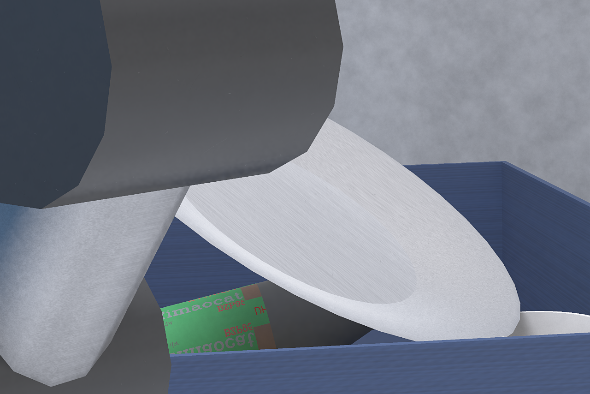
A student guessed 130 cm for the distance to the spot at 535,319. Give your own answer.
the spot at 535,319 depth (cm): 96
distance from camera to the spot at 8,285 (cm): 46
